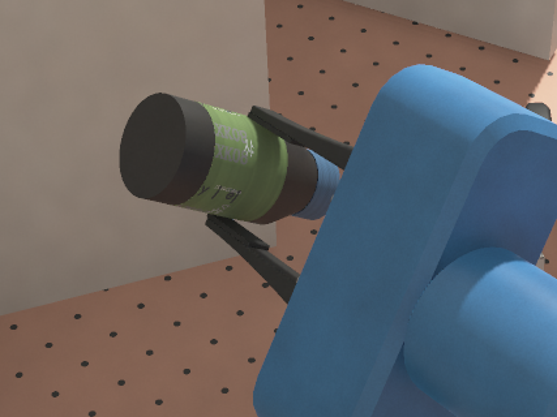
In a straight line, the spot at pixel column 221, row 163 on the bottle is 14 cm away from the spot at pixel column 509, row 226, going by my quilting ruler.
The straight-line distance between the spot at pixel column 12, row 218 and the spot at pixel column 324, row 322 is 30 cm.
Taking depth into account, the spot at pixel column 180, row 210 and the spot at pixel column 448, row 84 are 32 cm apart.
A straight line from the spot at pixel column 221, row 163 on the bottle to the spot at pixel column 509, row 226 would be 14 cm long.
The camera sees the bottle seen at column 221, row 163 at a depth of 69 cm.
